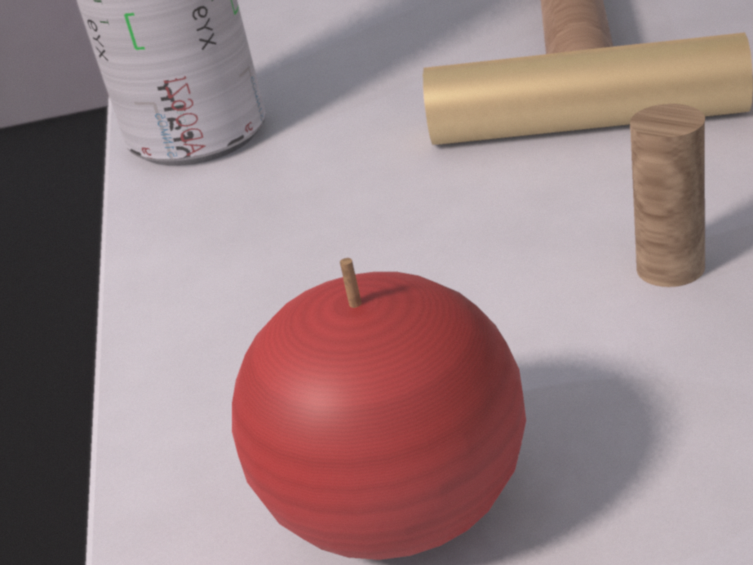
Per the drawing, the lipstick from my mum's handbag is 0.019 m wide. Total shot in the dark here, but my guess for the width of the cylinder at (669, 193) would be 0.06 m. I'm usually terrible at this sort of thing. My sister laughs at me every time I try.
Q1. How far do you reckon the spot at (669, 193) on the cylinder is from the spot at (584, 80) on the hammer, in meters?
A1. Approx. 0.097 m

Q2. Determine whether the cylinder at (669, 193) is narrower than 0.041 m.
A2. Yes

